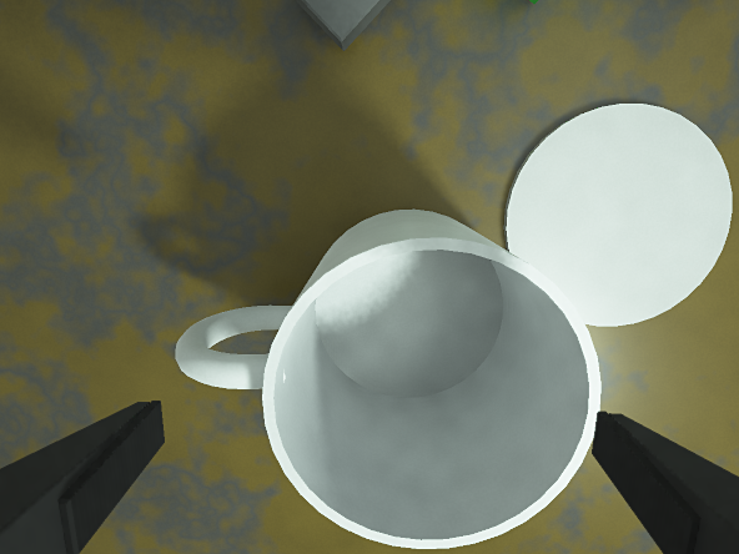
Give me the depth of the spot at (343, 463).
Approximately 0.152 m

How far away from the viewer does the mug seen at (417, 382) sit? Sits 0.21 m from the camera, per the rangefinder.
0.21 m

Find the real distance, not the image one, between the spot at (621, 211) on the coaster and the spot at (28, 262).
Approximately 0.255 m

